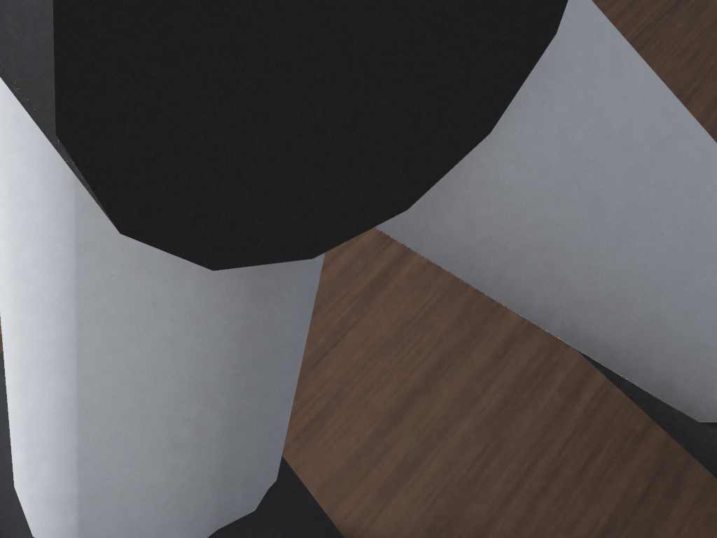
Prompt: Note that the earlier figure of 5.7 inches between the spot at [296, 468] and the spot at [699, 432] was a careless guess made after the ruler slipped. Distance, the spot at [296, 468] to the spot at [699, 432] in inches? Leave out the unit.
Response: 7.4

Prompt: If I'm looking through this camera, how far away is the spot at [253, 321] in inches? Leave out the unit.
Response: 8.4

